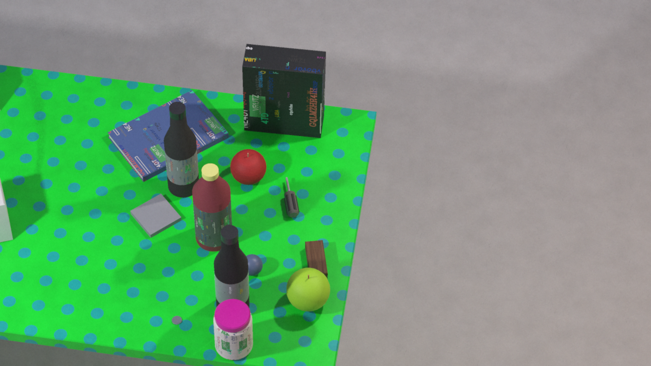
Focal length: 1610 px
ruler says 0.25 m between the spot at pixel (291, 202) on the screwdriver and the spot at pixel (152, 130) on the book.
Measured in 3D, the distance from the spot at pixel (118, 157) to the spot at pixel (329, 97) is 0.87 m.
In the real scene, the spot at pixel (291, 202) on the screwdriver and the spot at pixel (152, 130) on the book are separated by 0.25 m, point to point.
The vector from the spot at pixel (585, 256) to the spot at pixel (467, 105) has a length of 0.41 m.
